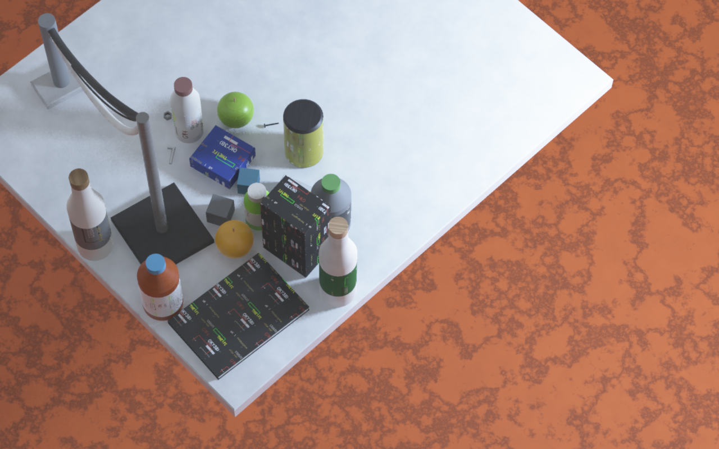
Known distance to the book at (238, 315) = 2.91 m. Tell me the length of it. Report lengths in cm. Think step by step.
Depth = 291.0 cm, as given
Endpoints: (192, 350), (284, 280)
Size in pixels = sqrt((284 - 192)^2 + (350 - 280)^2) = 116 px
Focal length ≈ 1880 px
Physical size = depth * size in pixels / focal length = 291.0 * 116 / 1880 = 18.0 cm
